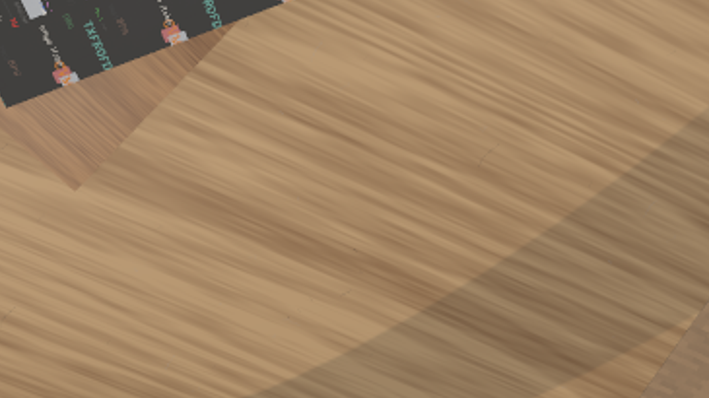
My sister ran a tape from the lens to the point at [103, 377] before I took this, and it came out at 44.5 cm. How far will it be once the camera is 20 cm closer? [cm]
That would be 24.5 cm.
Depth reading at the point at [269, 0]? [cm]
The camera is 36.5 cm from the point at [269, 0].
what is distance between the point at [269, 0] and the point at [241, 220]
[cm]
It comes to 11.3 cm.
